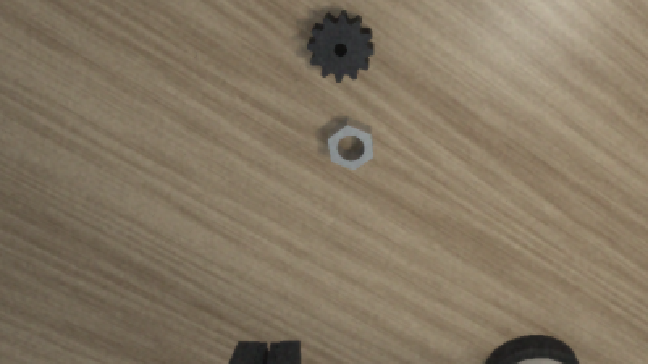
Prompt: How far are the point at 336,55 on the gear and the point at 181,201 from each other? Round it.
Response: About 0.18m

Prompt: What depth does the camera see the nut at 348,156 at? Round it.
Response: About 0.43m

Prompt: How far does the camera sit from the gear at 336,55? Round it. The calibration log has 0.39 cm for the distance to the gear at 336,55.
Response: I think there's been a mix-up: it looks like 0.39m, not 0.39 cm.

